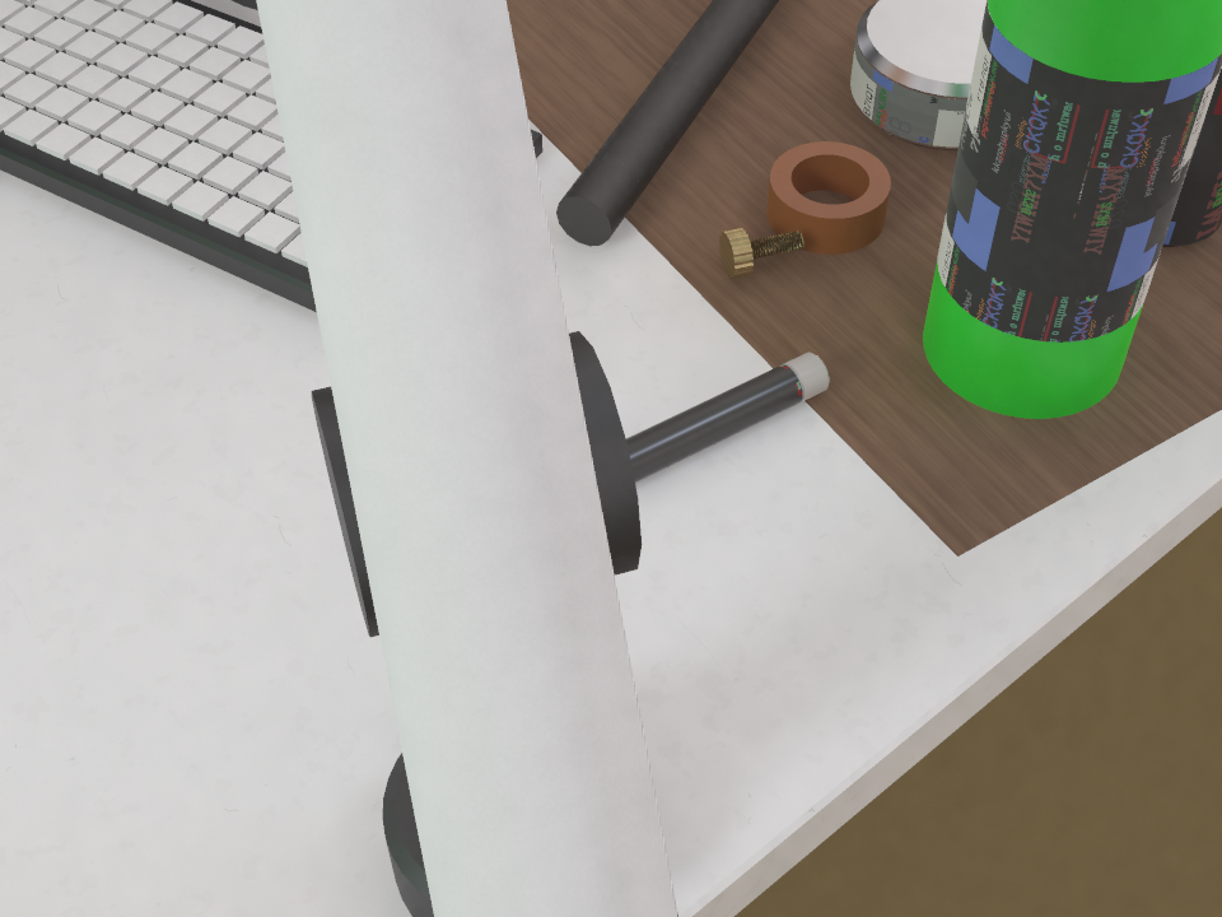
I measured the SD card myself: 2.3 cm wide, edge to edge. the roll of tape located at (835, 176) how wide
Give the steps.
Depth ≈ 65.5 cm
Edge pixels: (769, 189), (886, 206)
Size in pixels = √((886 - 769)² + (206 - 189)²) = 118 px
Focal length ≈ 1620 px
True size = depth · size in pixels / focal length = 65.5 · 118 / 1620 = 4.8 cm
